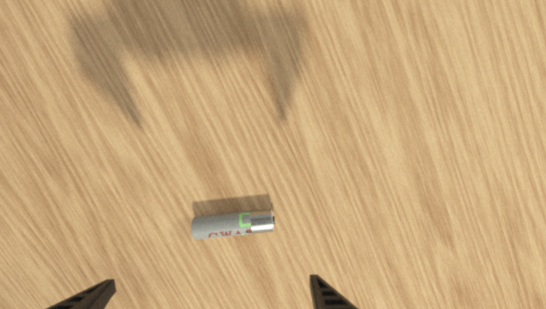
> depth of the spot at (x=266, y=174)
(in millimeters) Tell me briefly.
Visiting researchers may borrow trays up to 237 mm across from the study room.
The depth of the spot at (x=266, y=174) is 177 mm.
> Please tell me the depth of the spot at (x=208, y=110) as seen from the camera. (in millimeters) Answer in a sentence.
The spot at (x=208, y=110) has a depth from the camera of 169 mm.
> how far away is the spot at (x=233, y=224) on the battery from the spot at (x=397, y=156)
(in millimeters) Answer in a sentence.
A string stretched from the spot at (x=233, y=224) on the battery to the spot at (x=397, y=156) would measure 111 mm.
